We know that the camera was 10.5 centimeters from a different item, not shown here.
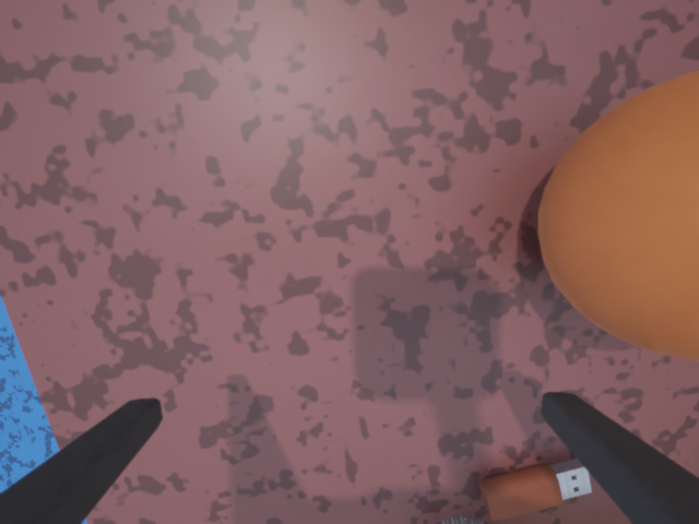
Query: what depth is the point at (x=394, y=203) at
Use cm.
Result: 11.4
